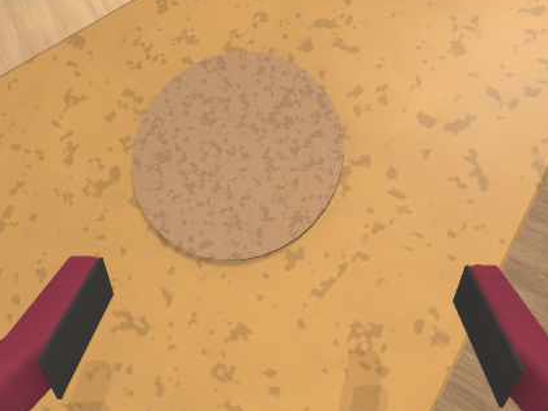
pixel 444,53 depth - 17.7 cm
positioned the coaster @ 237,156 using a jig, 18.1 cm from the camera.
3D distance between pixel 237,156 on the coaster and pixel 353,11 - 9 cm
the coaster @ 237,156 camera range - 18.1 cm
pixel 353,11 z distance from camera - 18.9 cm
